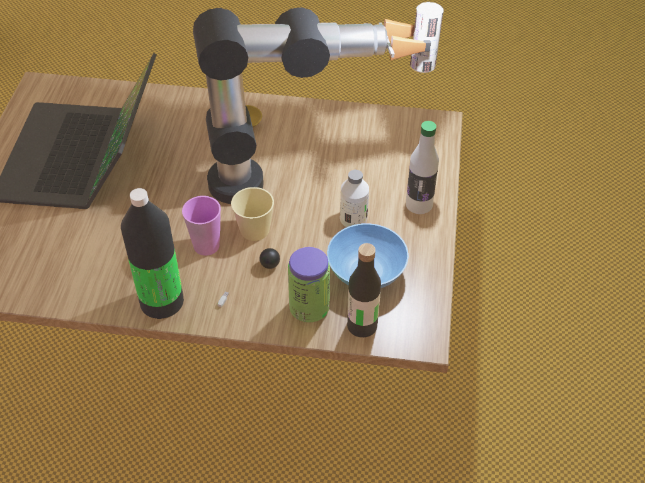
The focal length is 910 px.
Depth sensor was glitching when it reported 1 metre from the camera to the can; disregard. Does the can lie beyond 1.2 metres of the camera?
yep
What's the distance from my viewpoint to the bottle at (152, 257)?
about 1.7 metres
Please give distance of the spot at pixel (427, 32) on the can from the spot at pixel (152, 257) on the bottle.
about 0.7 metres
